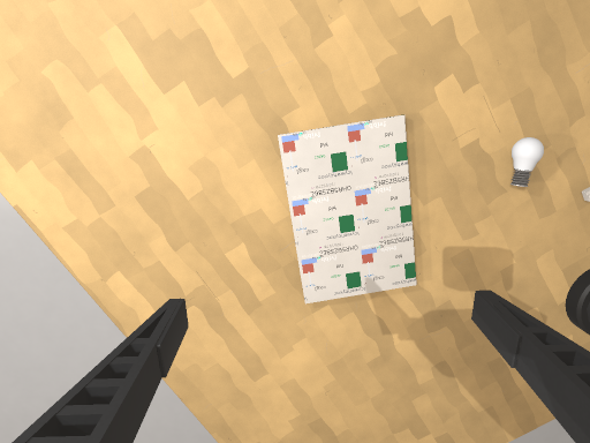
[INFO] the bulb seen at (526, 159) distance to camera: 0.37 m
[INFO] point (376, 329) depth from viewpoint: 0.44 m
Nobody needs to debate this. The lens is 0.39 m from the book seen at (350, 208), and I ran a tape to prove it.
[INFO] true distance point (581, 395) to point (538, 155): 0.37 m
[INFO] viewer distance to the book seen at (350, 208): 0.39 m
